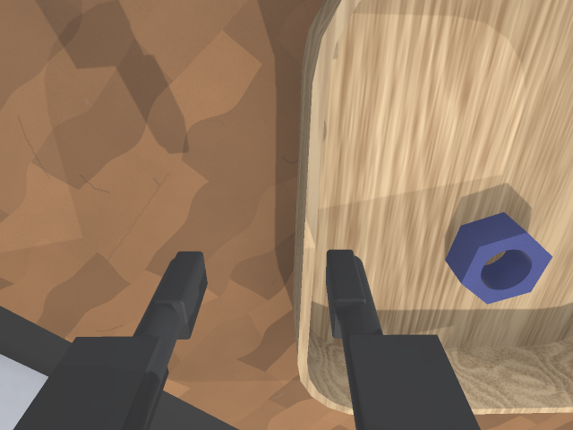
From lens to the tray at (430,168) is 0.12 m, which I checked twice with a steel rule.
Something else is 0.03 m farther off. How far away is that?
0.15 m
